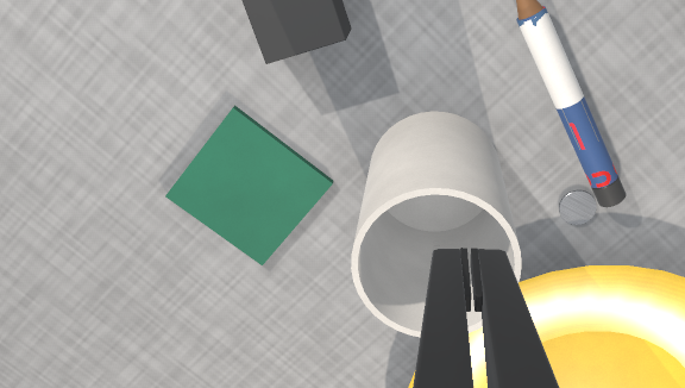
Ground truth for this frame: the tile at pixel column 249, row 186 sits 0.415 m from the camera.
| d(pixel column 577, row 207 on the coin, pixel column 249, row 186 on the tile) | 0.176 m. |
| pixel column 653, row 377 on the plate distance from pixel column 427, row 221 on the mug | 0.166 m. |
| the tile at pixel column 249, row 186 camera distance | 0.415 m. |
